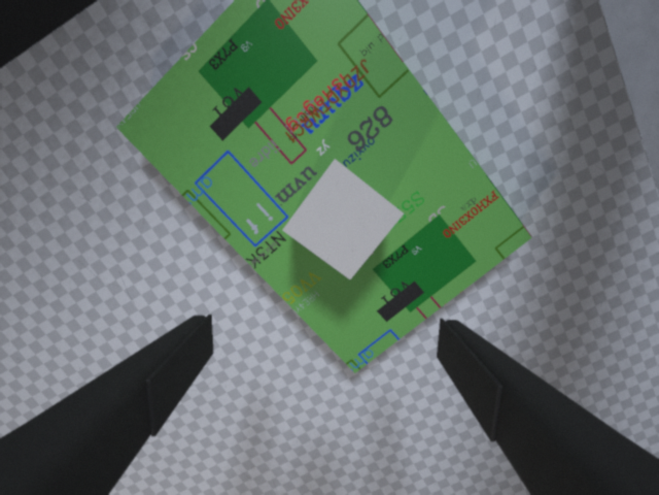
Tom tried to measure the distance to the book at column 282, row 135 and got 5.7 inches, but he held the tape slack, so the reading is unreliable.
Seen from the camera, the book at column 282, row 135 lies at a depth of 7.7 inches.
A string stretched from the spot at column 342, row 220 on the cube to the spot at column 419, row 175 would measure 2.9 inches.
